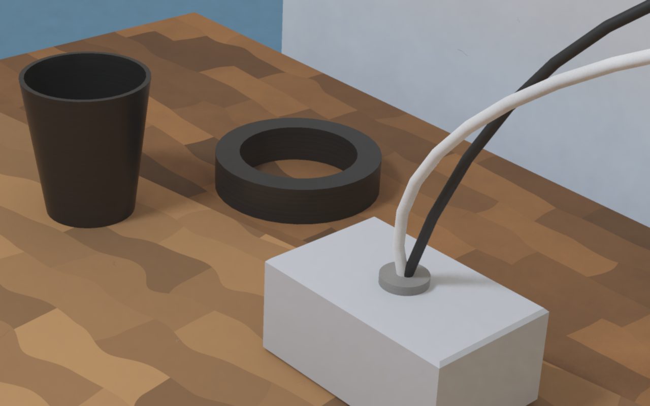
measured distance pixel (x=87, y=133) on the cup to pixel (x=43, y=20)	2120 mm
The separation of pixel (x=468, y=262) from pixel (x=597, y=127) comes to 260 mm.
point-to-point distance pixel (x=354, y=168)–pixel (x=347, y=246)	172 mm
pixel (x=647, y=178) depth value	1054 mm
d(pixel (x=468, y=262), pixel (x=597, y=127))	260 mm
